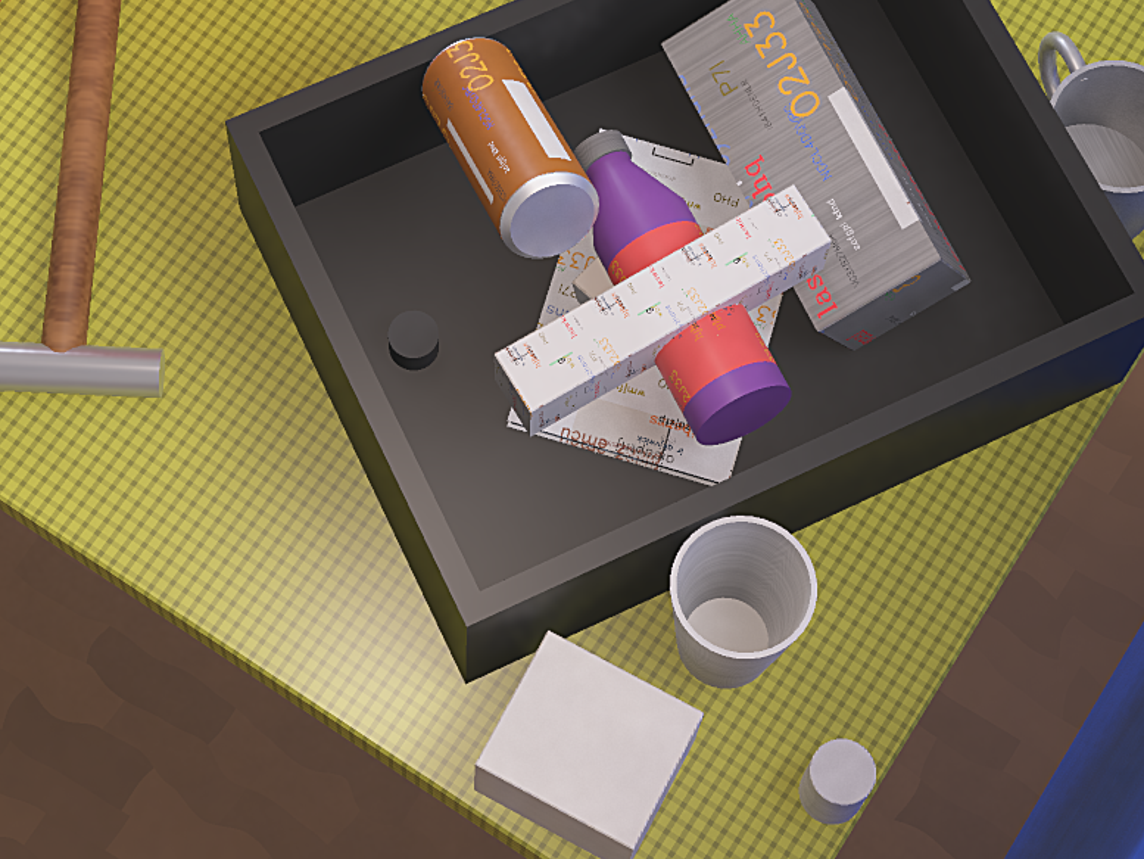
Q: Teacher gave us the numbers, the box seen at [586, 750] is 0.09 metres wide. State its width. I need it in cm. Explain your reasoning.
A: True size ≈ 9.0 cm (from the question)
No estimate is needed, so the answer is 9.0 cm.
